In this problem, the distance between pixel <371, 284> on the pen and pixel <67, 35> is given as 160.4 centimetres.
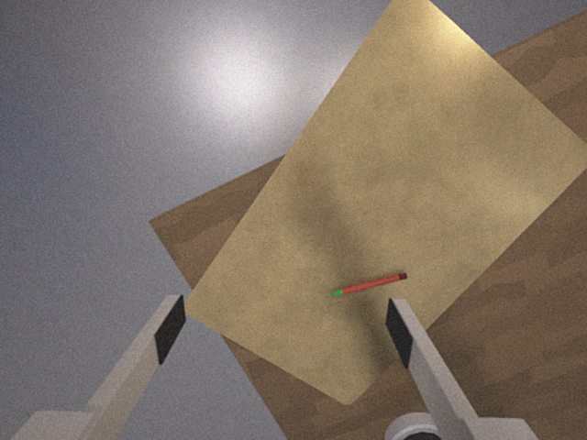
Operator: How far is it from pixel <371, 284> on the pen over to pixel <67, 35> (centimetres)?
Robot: 160.4
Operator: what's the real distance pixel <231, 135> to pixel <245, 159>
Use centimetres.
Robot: 12.3
